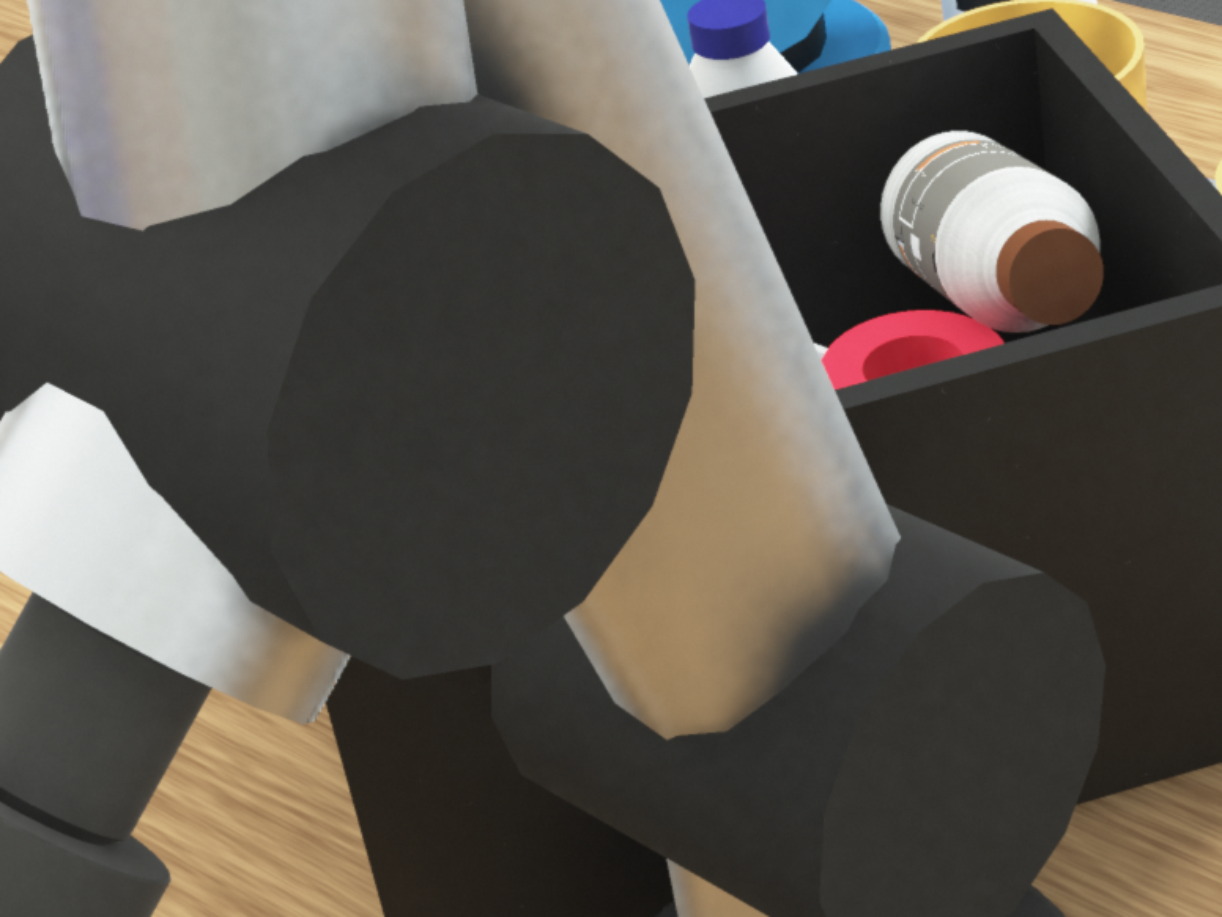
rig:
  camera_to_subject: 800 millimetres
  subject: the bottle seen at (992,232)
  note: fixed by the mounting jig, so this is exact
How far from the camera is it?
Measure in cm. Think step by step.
Depth = 80.0 cm (given)
Answer: 80.0 cm
